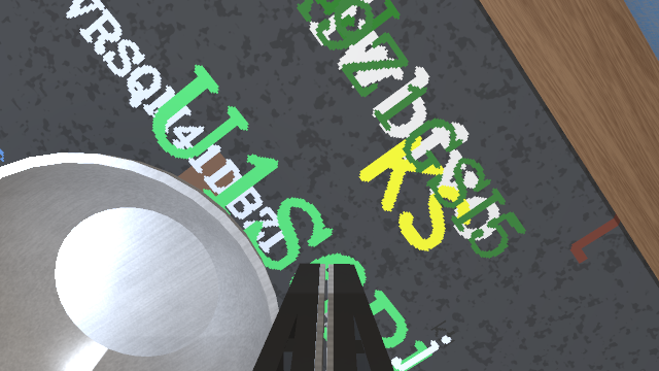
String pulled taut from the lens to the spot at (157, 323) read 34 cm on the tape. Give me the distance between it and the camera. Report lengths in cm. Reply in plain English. In camera coordinates, the spot at (157, 323) has a depth of 34 cm.
